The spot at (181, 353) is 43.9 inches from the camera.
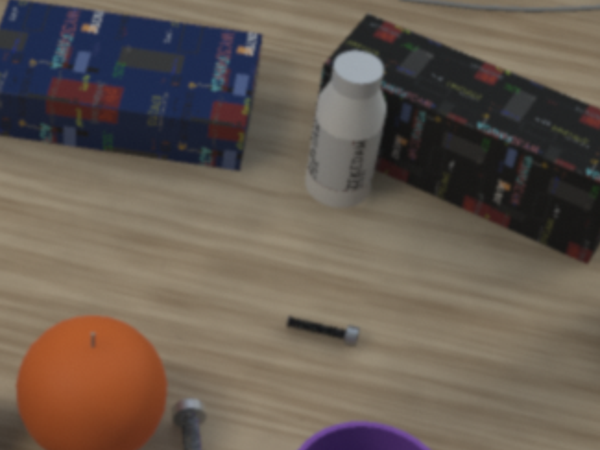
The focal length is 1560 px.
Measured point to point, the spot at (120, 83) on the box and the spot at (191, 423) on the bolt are 12.4 inches apart.
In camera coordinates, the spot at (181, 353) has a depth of 43.9 inches.
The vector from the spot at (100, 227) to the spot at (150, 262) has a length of 2 inches.
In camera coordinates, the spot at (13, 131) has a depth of 48.9 inches.
